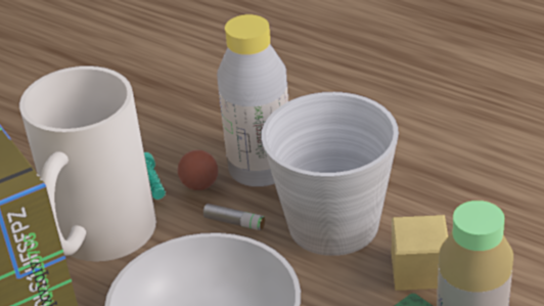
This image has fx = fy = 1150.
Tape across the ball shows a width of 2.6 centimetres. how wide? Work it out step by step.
Real span: about 2.6 cm, as given
No estimate is needed, so the answer is 2.6 cm.
